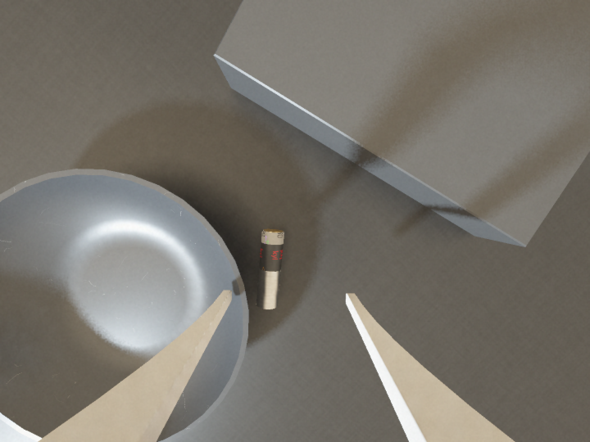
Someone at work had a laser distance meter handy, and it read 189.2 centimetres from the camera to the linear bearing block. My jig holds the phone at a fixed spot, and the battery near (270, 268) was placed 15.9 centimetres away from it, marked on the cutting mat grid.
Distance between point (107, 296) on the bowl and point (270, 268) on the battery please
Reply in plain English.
I get 11.1 centimetres.
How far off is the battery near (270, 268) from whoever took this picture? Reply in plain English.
You said it's 15.9 centimetres.
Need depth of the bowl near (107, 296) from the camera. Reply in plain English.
The depth is 16.9 centimetres.
